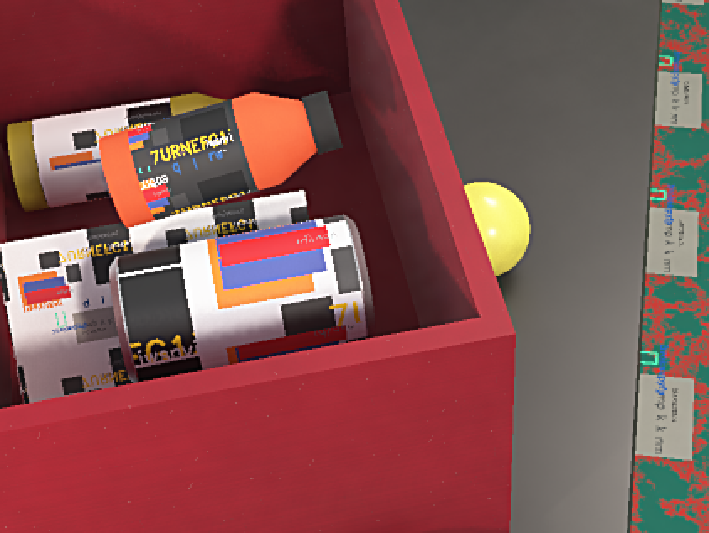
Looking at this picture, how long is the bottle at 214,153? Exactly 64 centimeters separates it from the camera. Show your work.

Distance from the camera ≈ 64.0 cm (as stated)
Opposite edges: (107, 184), (333, 118)
Apparent size = sqrt((333 - 107)^2 + (184 - 118)^2) = 235 px
Focal length ≈ 1450 px
Actual size = distance from the camera * apparent size / focal length = 64.0 * 235 / 1450 = 10.4 cm
